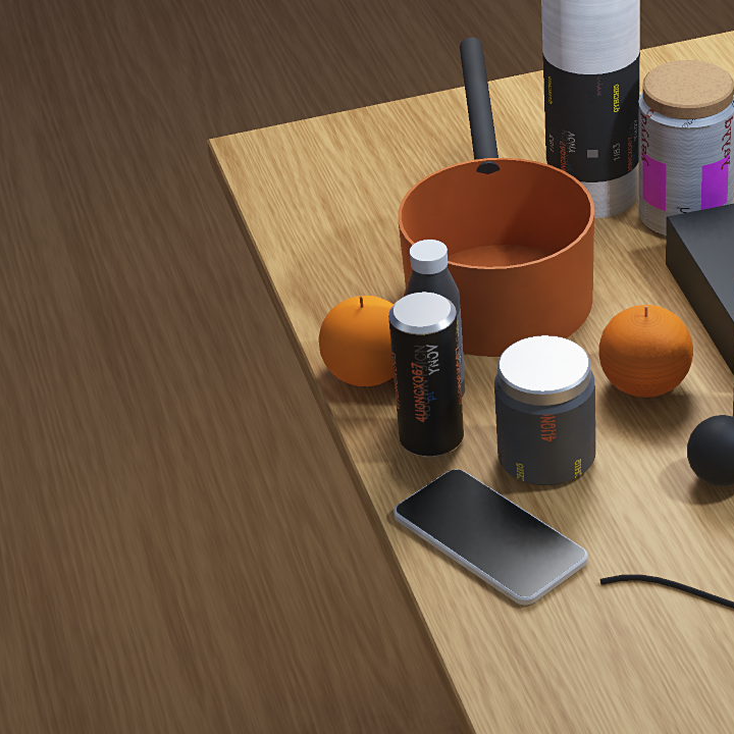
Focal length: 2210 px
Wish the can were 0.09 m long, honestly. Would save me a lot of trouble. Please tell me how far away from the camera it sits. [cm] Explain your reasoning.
Actual span ≈ 14.0 cm
Opposite edges: (421, 292), (431, 457)
Span in the image = sqrt((431 - 421)^2 + (457 - 292)^2) = 165 px
Distance from the camera = focal length * actual span / span in the image = 2210 * 14.0 / 165 = 187.5 cm
